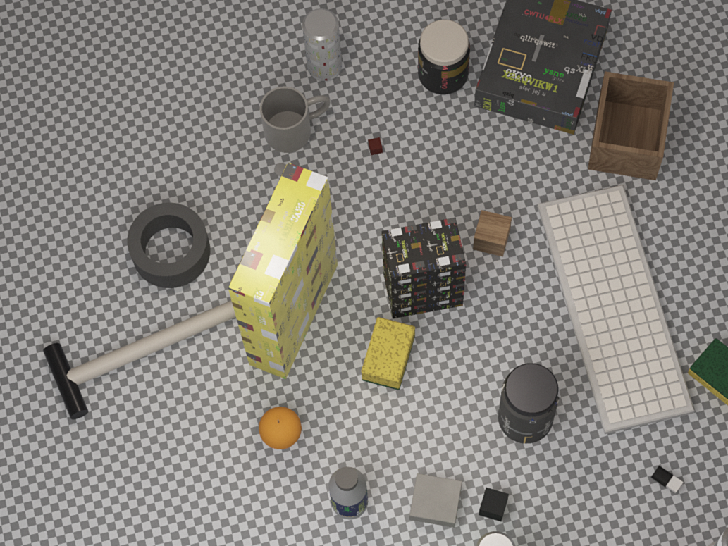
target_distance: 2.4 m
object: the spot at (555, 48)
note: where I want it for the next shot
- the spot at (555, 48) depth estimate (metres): 2.6
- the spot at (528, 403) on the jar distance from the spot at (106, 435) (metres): 0.6
